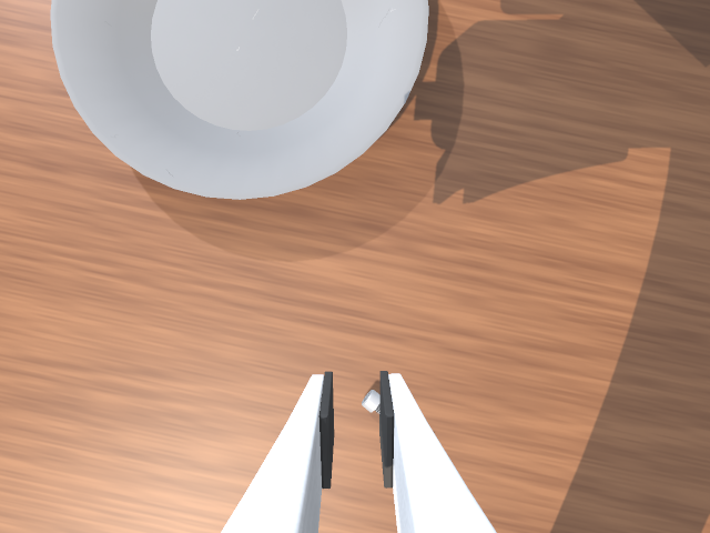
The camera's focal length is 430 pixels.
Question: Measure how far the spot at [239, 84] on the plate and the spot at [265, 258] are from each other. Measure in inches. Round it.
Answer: 3

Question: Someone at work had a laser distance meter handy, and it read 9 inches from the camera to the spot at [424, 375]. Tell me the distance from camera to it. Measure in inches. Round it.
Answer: 9

